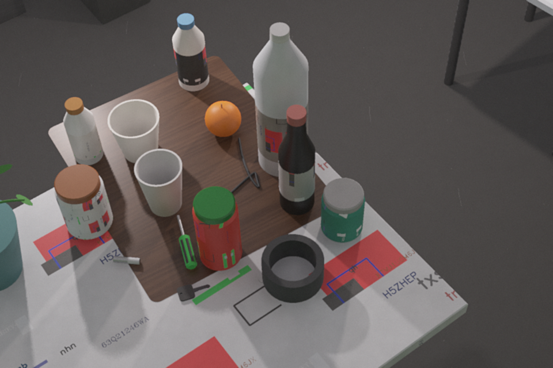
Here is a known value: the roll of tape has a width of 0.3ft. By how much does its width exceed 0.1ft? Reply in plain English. Going by the figure you gave, it's 0.2ft.
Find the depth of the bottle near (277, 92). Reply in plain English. 4.3ft from the camera.
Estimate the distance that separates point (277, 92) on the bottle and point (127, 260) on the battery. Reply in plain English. It comes to 1.1ft.
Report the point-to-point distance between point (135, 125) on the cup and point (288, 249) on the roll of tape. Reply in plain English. I get 1.2ft.
